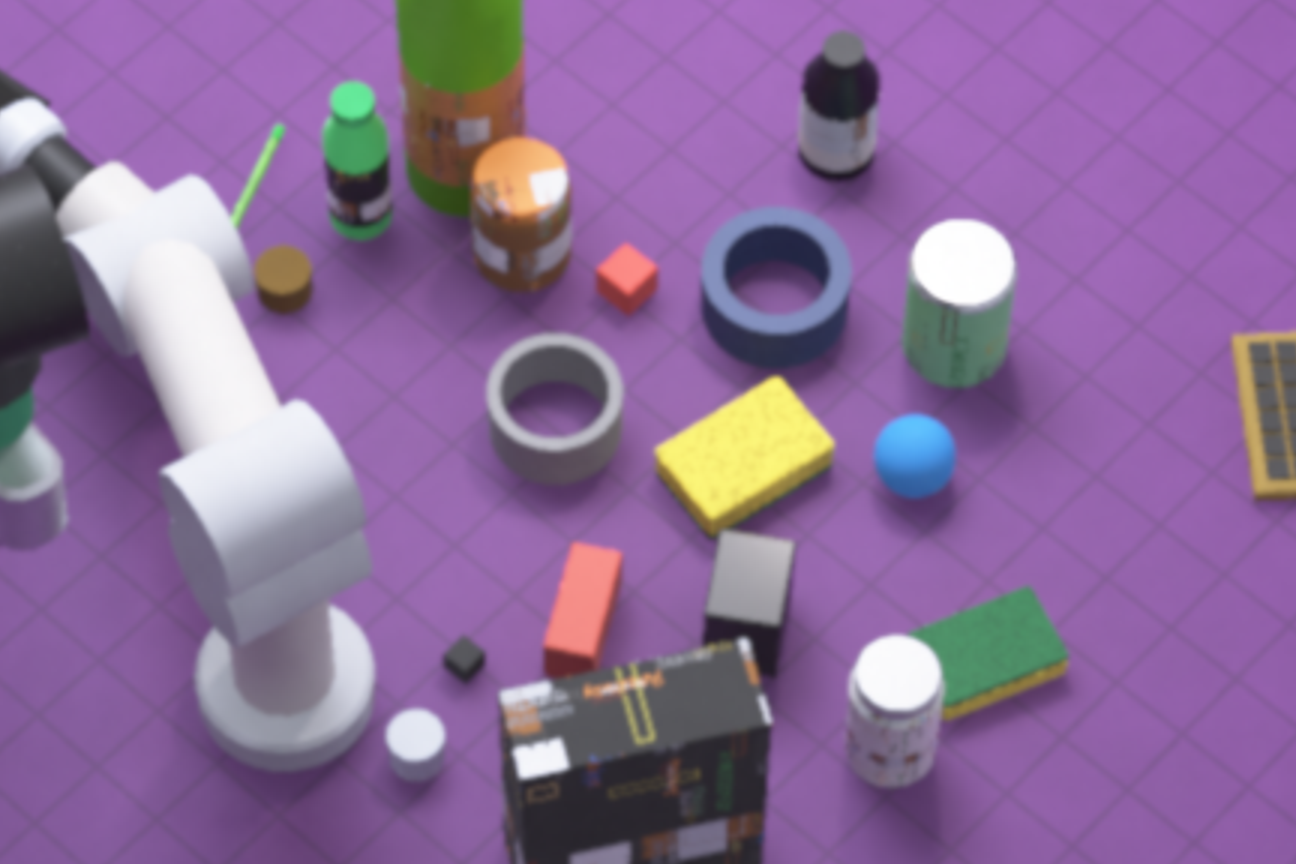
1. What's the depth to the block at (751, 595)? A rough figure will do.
That's 324 cm.
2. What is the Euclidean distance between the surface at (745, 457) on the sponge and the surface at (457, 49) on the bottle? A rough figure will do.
I get 34 cm.
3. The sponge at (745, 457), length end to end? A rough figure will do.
I'd put the sponge at (745, 457) at 11 cm.
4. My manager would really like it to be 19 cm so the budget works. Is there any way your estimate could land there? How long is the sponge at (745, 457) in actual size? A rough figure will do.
Looks like 11 cm.
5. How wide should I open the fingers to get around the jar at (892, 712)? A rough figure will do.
Somewhere near 6 cm.
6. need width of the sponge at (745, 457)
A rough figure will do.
Roughly 7 cm.
